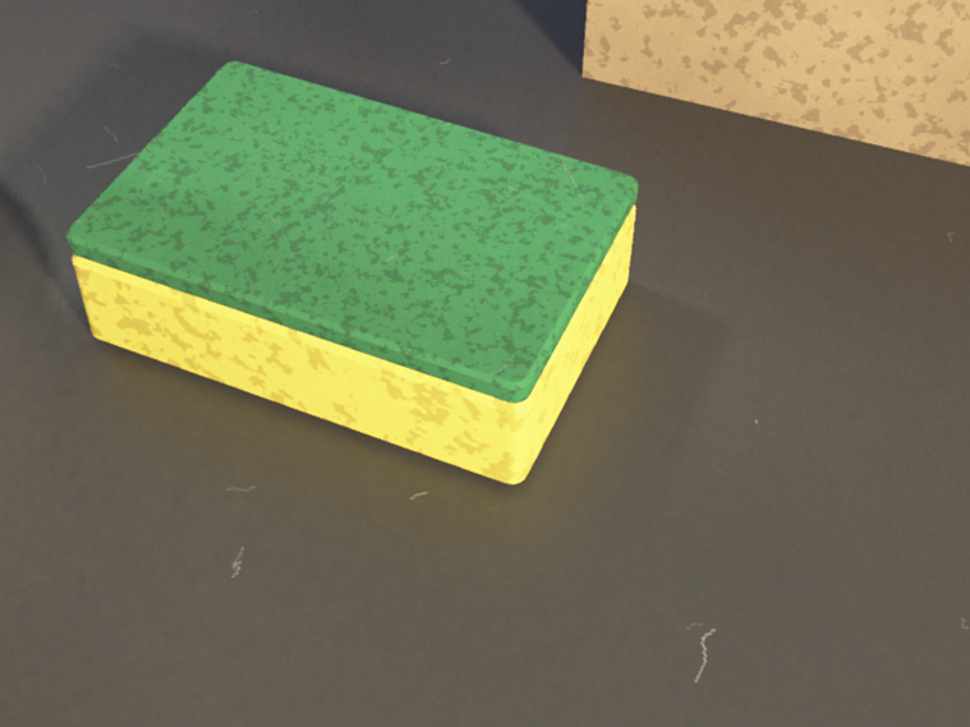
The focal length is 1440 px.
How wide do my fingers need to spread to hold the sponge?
7.2 centimetres
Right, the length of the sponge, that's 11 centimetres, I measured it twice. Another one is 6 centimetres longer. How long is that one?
17 centimetres
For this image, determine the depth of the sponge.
29.7 centimetres
